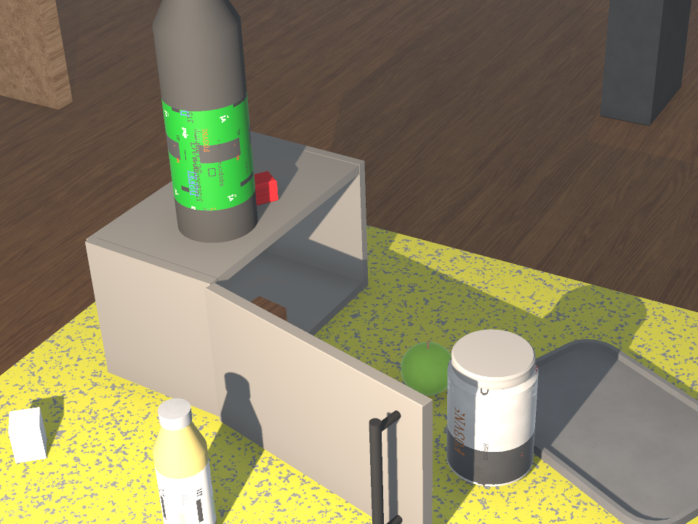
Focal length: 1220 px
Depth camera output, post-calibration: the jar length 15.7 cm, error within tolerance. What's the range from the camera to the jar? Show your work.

True size = 15.7 cm (as stated)
Endpoints: (487, 486), (495, 330)
Size in the image = √((495 - 487)² + (486 - 330)²) = 156 px
Depth = focal length × true size / size in the image = 1220 × 15.7 / 156 = 122.8 cm
